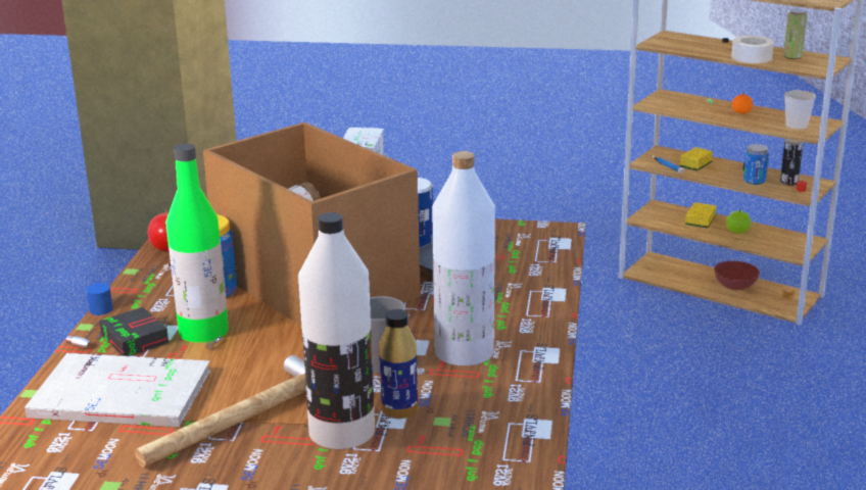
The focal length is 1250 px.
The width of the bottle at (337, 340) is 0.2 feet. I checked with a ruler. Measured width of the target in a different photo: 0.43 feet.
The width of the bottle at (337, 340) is 0.2 feet.
